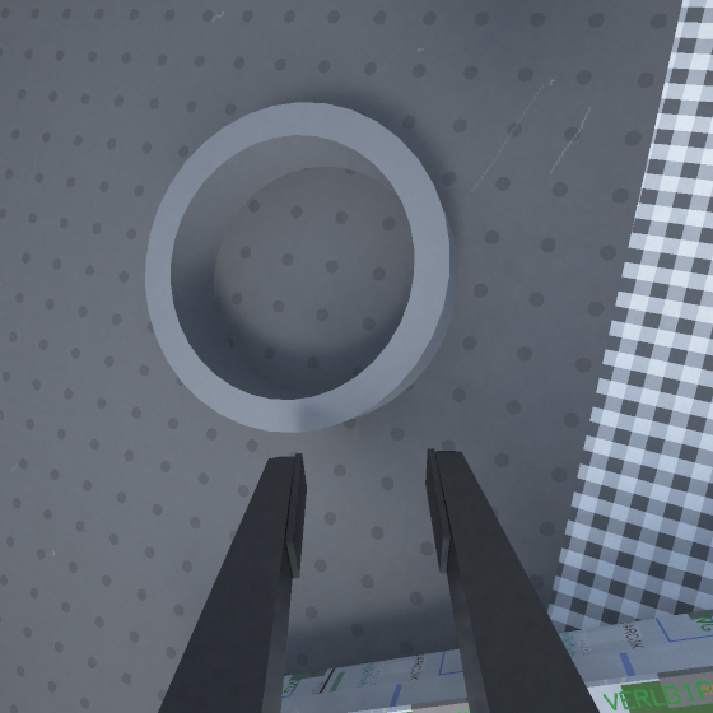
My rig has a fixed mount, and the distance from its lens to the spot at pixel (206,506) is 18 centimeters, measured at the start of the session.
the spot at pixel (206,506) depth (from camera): 18 centimeters
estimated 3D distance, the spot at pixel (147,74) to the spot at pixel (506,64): 13 centimeters
